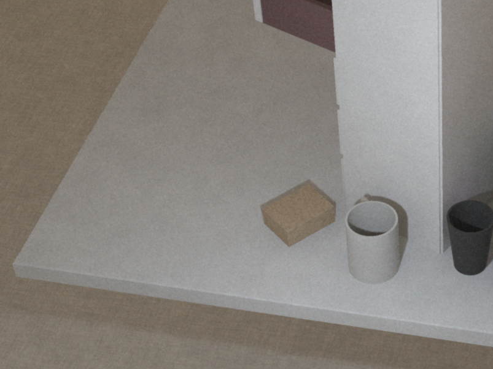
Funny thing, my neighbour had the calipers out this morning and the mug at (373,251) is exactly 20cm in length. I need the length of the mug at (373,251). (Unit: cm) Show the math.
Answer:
Real size = 20.0 cm (your figure)
So the length is 20.0 cm.
